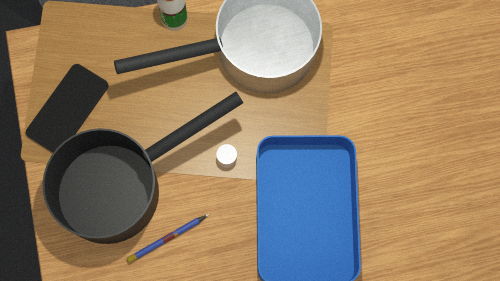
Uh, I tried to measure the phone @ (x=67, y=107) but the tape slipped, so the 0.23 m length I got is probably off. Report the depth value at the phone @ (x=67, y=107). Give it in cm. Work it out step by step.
Real size ≈ 14.8 cm
Edges: (41, 145), (93, 73)
Size in the image = √((93 - 41)² + (145 - 73)²) = 89 px
Focal length ≈ 800 px
Distance = focal length · real size / size in the image = 800 · 14.8 / 89 = 133.0 cm
